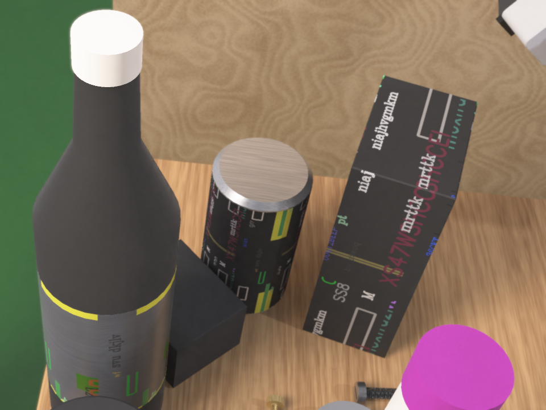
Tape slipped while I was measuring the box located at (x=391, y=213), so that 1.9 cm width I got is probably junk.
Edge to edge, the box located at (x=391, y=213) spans 6.1 cm.
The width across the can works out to 6.3 cm.
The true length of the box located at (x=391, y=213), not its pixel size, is 19 cm.
